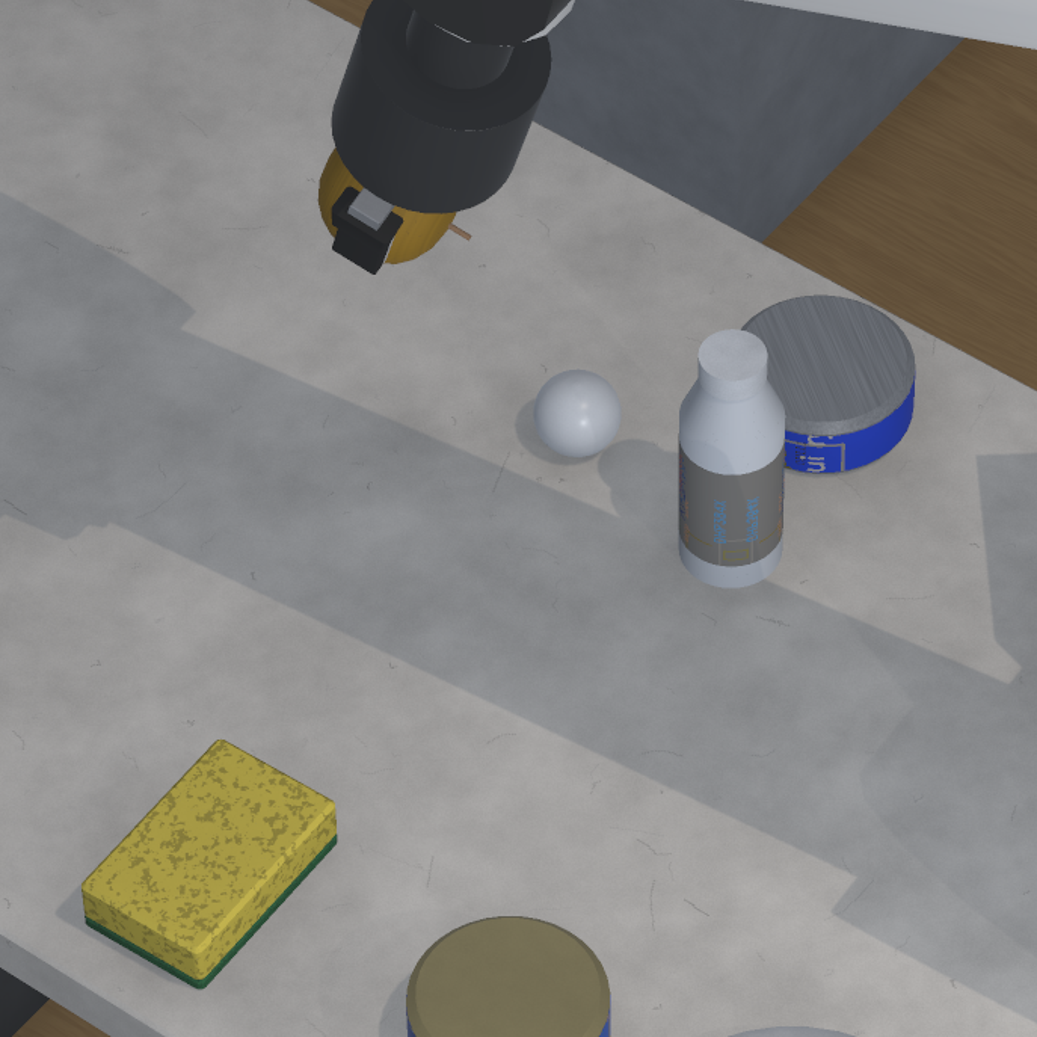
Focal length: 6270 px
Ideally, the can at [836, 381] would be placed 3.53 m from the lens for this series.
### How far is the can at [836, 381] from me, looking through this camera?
2.83 m.

